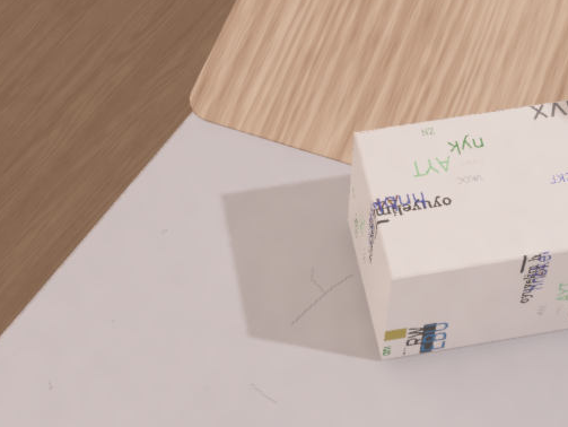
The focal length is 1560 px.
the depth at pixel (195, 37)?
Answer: roughly 1.975 m
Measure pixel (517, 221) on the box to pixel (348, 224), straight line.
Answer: roughly 0.11 m
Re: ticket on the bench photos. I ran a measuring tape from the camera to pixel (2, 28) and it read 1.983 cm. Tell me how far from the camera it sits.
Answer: About 1.983 m, going by the photo. Is 1.983 cm a typo?
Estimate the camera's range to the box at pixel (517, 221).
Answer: roughly 0.645 m
